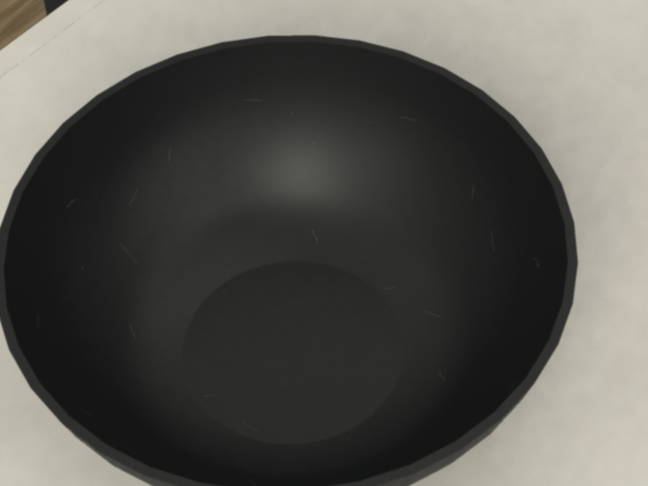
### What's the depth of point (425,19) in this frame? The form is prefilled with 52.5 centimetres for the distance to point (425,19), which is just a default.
70.6 centimetres

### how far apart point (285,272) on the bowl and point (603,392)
11.2 centimetres

